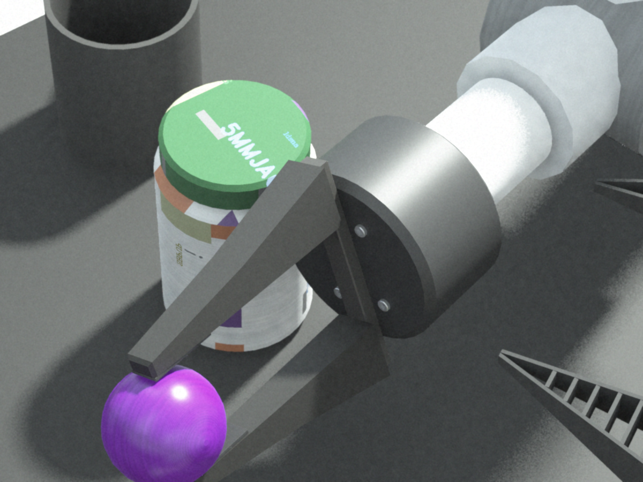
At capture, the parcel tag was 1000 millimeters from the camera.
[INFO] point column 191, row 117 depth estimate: 707 millimeters
